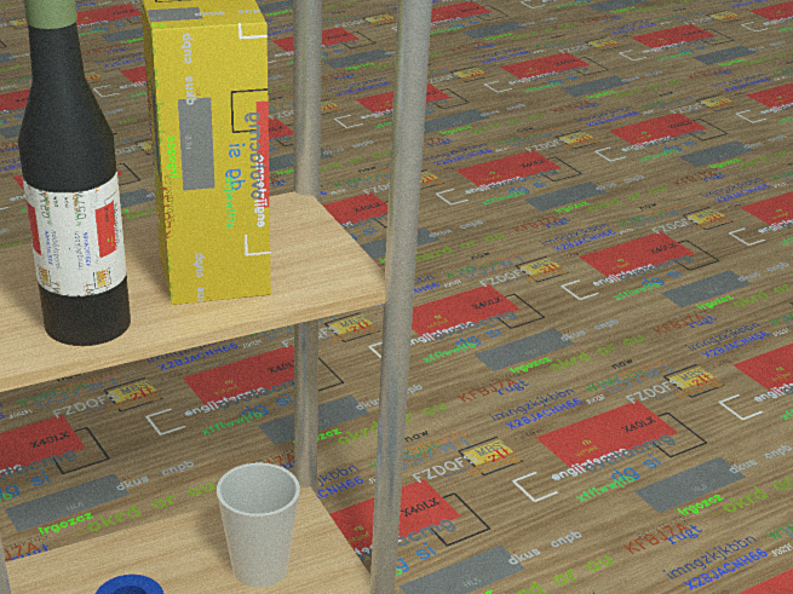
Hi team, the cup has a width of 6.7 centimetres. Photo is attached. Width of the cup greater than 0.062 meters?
yes
